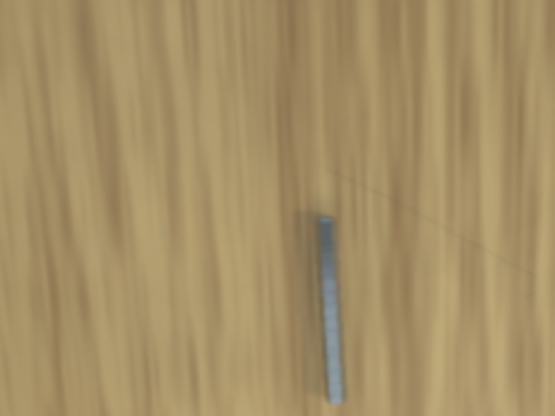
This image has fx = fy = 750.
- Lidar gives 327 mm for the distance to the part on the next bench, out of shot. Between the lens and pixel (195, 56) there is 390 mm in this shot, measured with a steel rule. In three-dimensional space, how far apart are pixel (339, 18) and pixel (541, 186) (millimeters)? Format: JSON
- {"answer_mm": 134}
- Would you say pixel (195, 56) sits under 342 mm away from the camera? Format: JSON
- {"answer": false}
